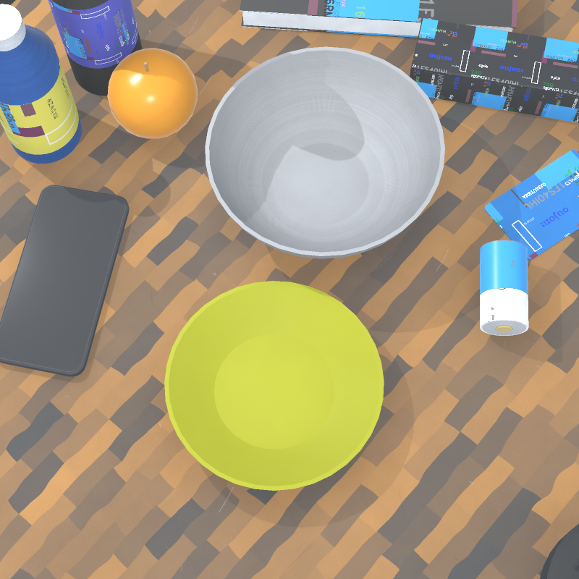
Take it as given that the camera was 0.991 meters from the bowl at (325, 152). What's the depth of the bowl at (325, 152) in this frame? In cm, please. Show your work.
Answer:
Distance from the camera ≈ 99.1 cm (given)
So the depth is 99.1 cm.
